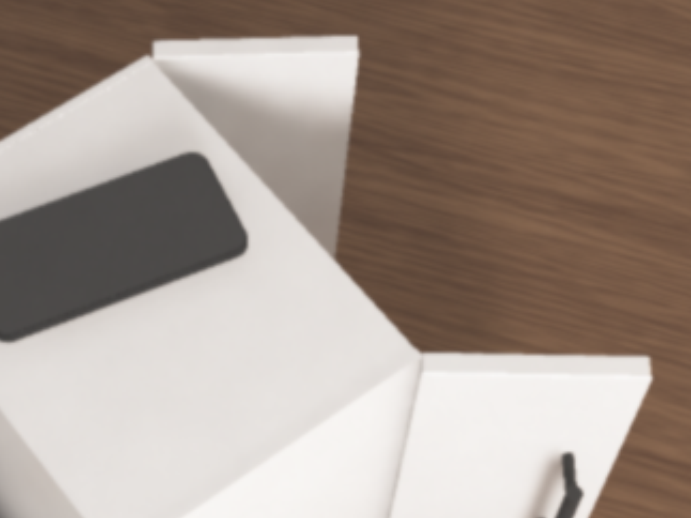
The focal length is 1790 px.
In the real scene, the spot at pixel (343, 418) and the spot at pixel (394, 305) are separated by 380 millimetres, point to point.
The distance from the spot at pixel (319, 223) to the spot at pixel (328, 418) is 319 millimetres.
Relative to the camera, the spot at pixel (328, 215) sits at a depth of 1277 millimetres.
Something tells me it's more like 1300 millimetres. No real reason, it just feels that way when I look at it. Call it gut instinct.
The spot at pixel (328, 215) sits 1277 millimetres from the camera.
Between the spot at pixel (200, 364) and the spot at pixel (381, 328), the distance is 106 millimetres.
